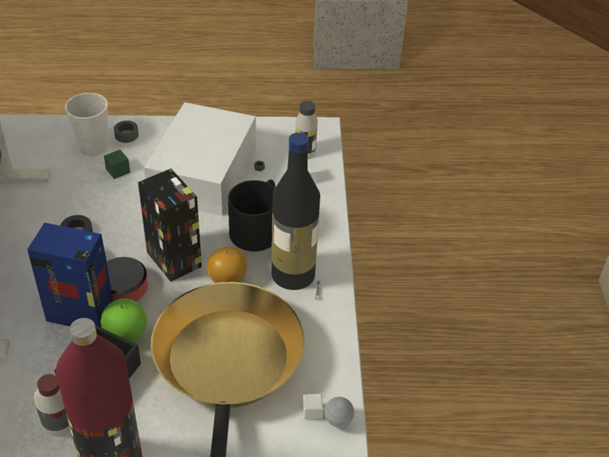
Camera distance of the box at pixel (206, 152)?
165.4 cm
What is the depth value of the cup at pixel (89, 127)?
169.9 cm
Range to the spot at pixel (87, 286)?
136.8 cm
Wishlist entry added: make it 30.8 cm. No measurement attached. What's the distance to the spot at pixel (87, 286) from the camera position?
136.8 cm
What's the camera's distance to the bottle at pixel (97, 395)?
109 cm
